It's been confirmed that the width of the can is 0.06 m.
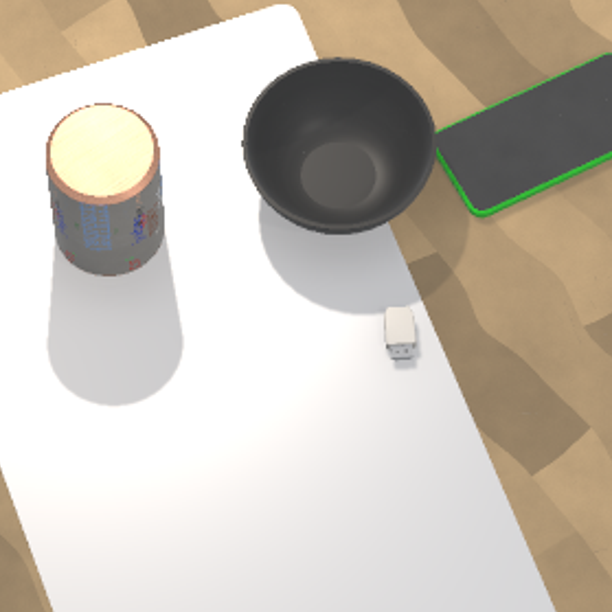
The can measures 0.06 m across.
